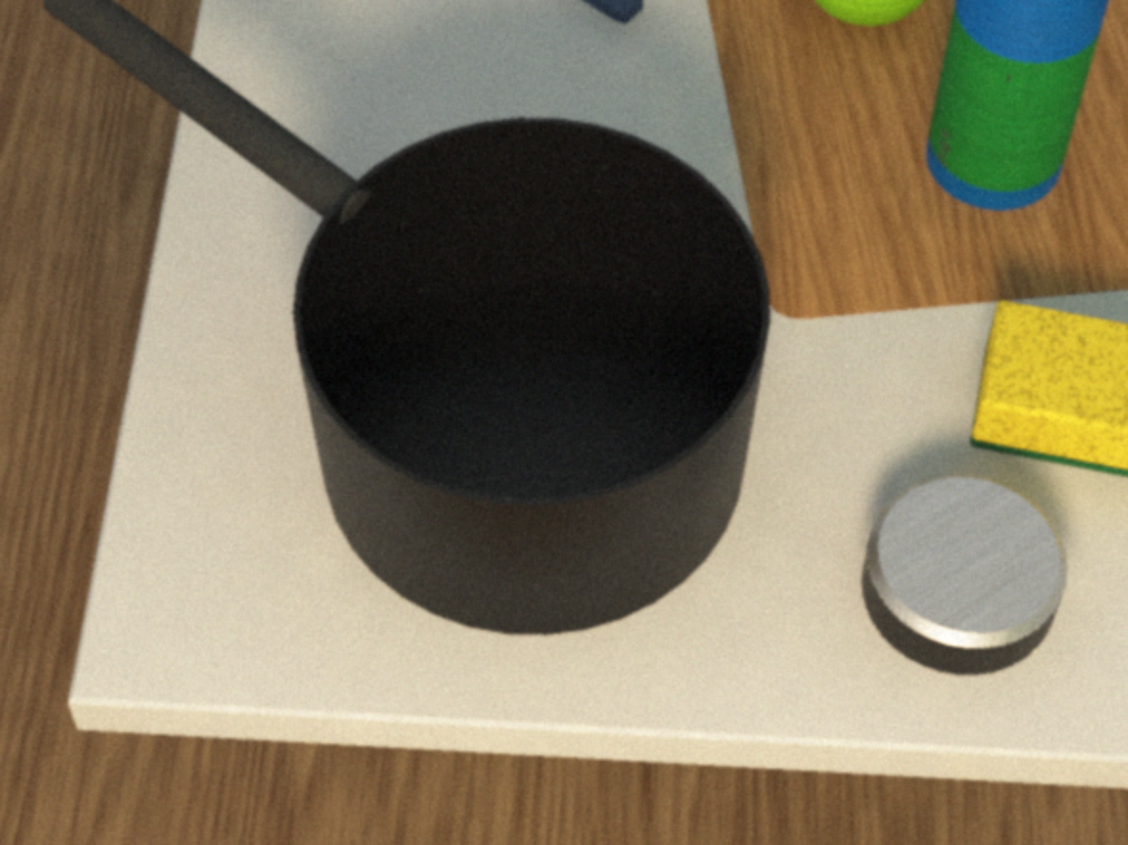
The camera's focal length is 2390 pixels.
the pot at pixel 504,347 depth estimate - 112.1 cm
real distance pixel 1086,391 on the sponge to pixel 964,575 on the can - 11.2 cm
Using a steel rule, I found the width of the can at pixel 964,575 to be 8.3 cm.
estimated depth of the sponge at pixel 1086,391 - 106.4 cm
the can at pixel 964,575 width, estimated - 8.3 cm
